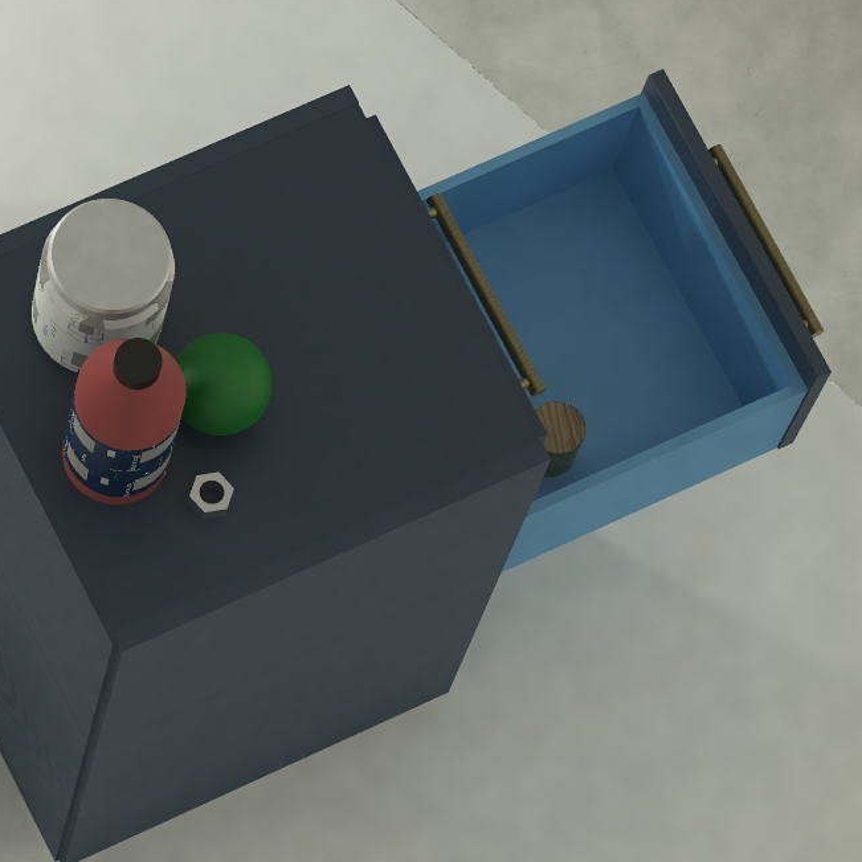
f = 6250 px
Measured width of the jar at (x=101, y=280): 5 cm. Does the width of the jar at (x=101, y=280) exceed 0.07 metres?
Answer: No
